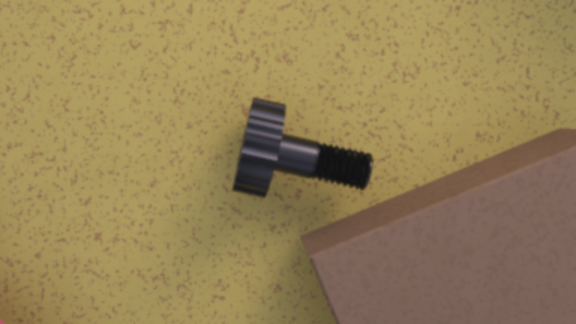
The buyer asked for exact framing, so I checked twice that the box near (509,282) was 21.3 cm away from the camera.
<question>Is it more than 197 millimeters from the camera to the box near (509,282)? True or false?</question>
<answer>true</answer>
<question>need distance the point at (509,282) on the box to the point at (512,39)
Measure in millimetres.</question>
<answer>96</answer>
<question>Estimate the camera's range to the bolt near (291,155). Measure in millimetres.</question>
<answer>208</answer>
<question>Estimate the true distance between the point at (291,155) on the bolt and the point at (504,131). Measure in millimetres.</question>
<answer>92</answer>
